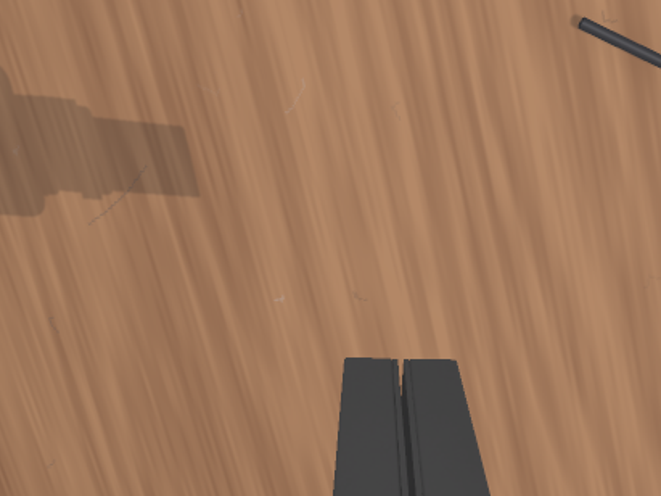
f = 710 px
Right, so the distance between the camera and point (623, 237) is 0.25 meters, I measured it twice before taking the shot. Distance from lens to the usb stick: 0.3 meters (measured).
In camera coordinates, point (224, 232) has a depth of 0.27 meters.
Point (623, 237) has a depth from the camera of 0.25 meters.
